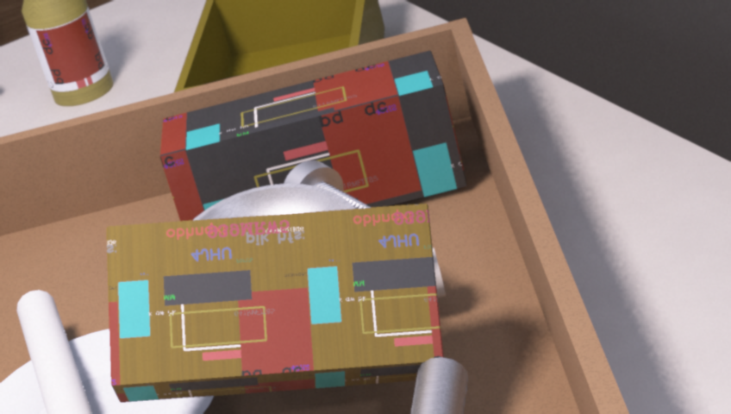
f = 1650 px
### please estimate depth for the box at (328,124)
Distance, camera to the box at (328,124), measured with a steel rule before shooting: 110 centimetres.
110 centimetres from the camera.

